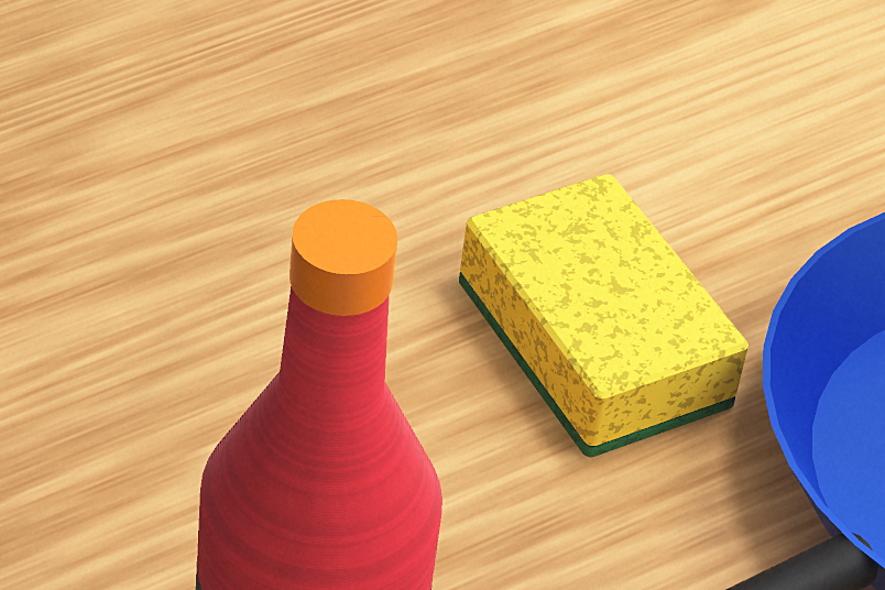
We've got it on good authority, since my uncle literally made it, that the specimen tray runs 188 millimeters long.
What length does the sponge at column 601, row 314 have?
around 116 millimeters
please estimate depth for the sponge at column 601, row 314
Looks like 1131 millimeters.
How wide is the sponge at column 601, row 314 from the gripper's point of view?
The sponge at column 601, row 314: about 80 millimeters.
